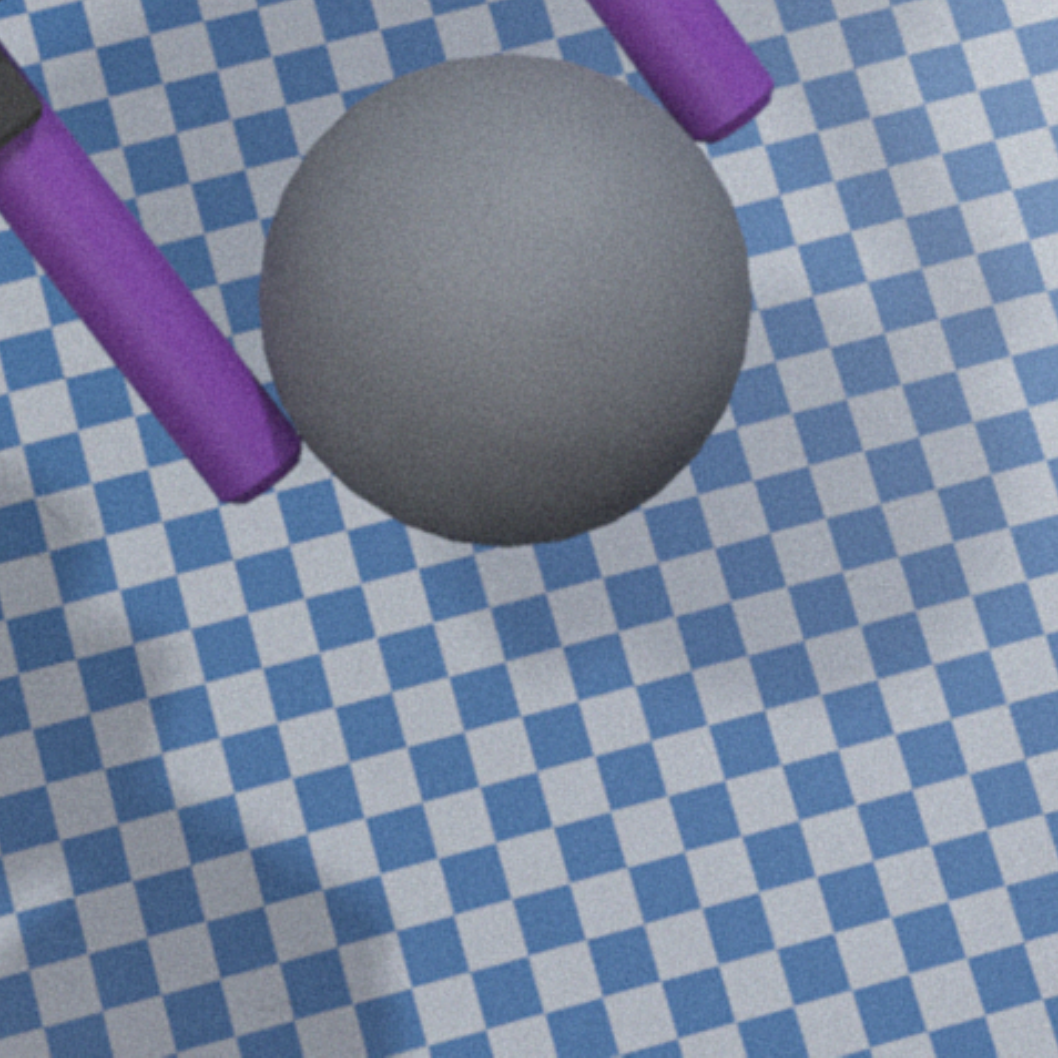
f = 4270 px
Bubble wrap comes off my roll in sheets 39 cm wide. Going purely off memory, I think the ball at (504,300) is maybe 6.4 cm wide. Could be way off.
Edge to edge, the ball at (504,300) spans 5.5 cm.
